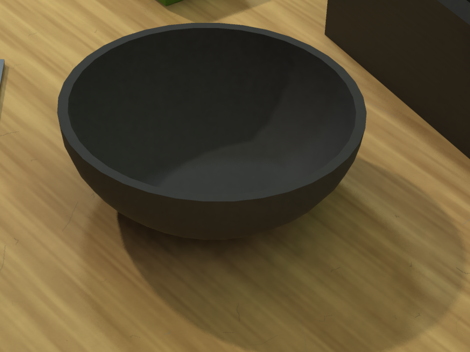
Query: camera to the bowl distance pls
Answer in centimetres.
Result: 47.2
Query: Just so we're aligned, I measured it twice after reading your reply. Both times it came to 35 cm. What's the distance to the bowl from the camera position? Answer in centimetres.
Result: 35
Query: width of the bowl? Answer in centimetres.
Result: 6.3
